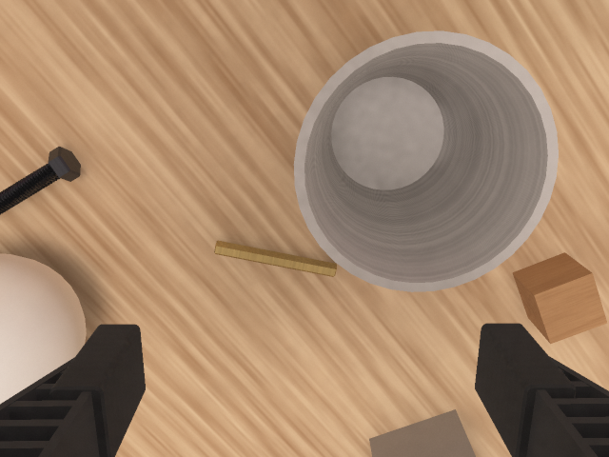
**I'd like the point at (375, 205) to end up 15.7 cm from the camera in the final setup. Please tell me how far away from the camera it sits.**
21.6 cm.

